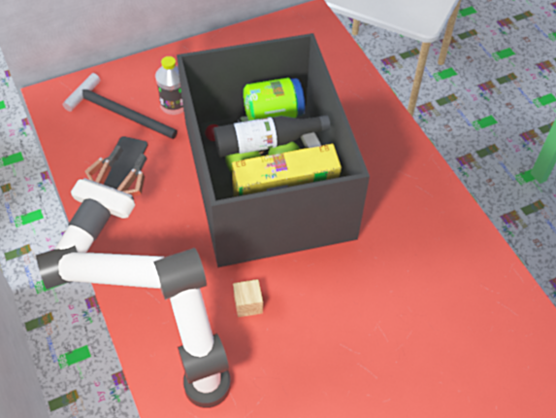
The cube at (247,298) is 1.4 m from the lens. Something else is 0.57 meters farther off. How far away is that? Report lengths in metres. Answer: 1.97 meters
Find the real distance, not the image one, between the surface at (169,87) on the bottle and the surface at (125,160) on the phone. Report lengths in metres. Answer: roughly 0.19 meters
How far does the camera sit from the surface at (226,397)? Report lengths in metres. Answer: roughly 1.33 meters
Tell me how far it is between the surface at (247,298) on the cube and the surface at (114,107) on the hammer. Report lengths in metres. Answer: roughly 0.59 meters
